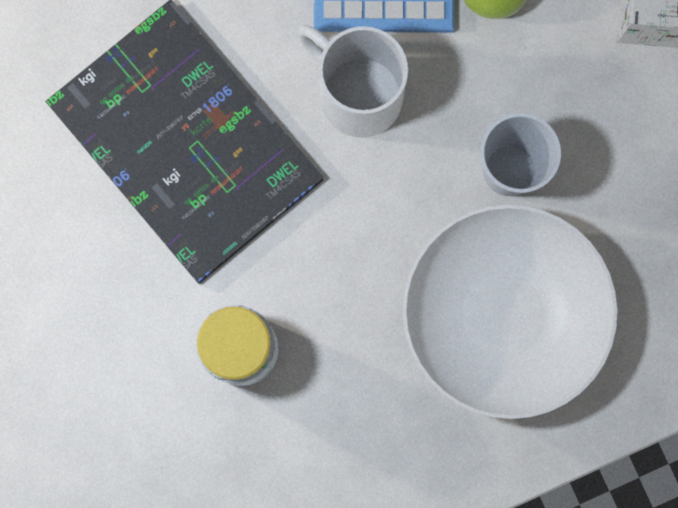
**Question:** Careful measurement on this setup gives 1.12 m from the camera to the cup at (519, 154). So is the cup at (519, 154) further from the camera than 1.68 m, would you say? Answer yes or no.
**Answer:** no

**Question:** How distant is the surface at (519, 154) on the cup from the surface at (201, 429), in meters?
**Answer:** 0.3 m

